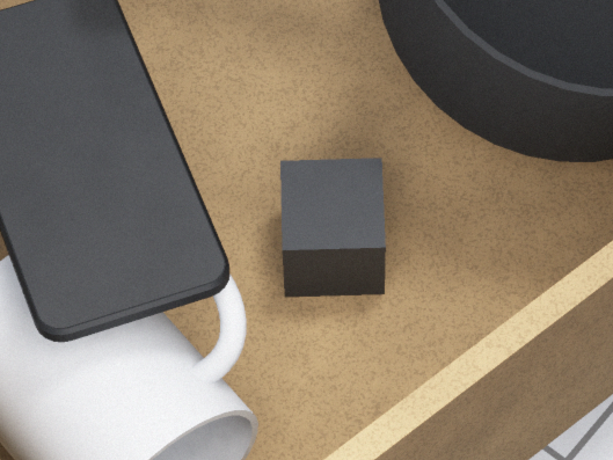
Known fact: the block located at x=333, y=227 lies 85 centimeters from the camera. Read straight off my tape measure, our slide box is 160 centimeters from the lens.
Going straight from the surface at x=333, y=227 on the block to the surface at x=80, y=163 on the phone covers 8.7 centimeters.
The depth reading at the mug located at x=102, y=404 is 78.9 centimeters.
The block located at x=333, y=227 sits 85 centimeters from the camera.
